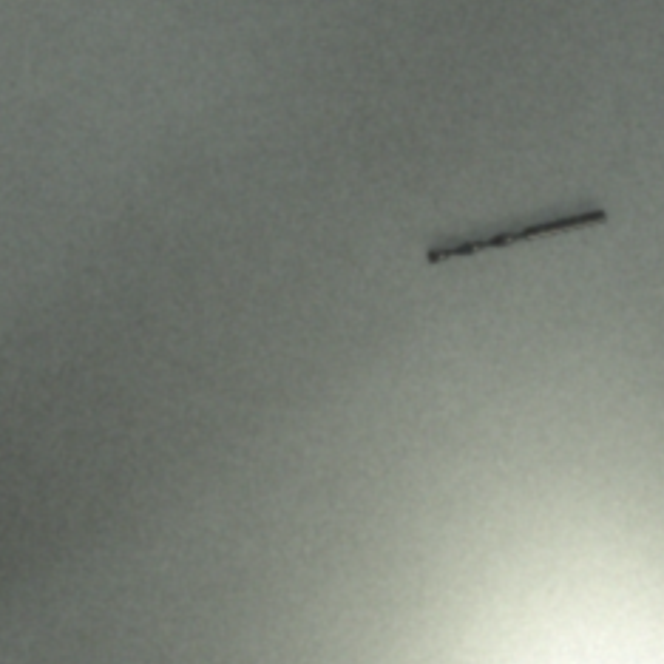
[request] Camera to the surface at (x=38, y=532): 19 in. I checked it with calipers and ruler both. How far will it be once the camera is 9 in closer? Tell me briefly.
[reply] That would be 10 in.
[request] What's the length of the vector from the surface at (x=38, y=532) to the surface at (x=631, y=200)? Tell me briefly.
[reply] Straight line: 12.1 in.
